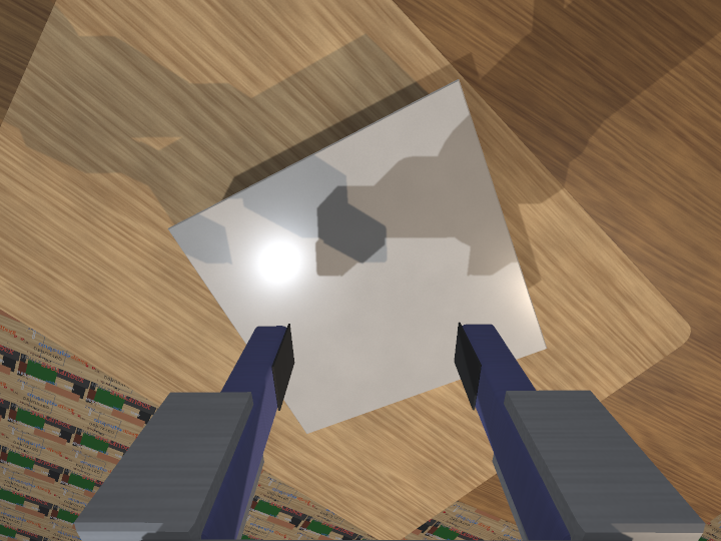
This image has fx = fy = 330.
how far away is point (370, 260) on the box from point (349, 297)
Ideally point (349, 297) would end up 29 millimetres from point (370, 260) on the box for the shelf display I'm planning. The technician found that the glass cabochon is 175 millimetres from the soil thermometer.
25 millimetres.
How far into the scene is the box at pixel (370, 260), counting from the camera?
187 millimetres.
